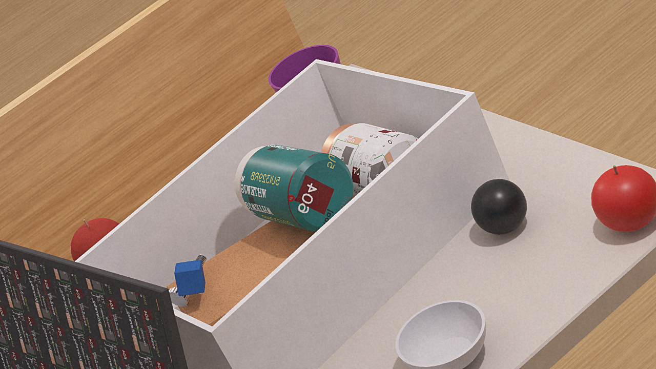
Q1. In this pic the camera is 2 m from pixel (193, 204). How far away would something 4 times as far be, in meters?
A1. 8 m

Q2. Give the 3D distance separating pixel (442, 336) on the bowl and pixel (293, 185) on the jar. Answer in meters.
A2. ~0.28 m

